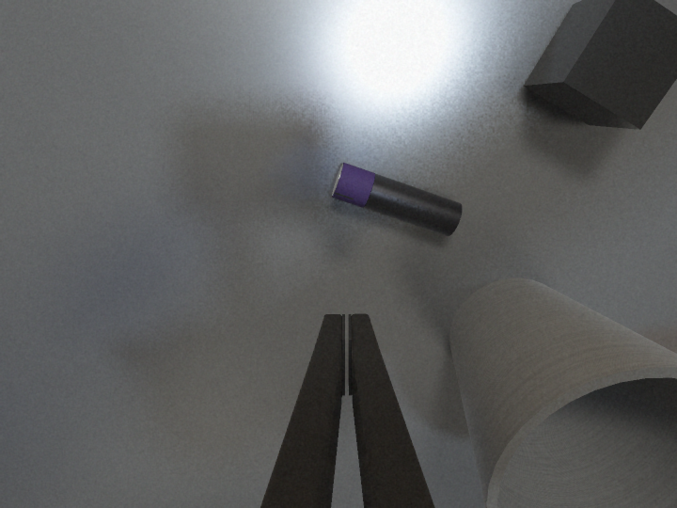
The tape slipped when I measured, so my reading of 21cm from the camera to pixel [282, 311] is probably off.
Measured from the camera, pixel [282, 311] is 20.1cm away.
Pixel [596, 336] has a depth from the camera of 13cm.
